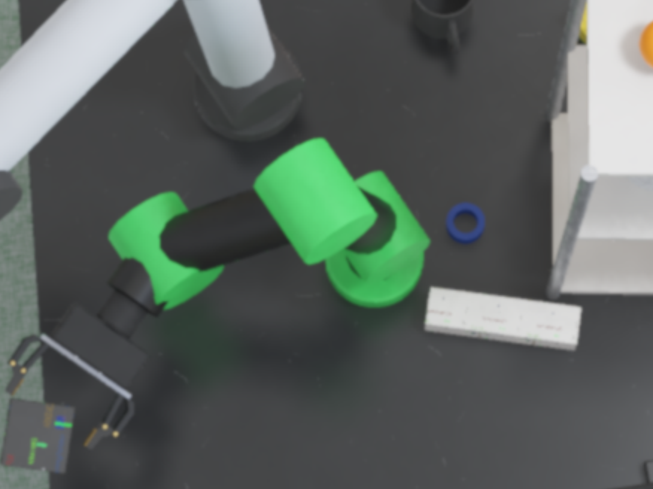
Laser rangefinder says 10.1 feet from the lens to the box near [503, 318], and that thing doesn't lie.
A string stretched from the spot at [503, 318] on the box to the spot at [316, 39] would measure 1.5 feet.
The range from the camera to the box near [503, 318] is 10.1 feet.
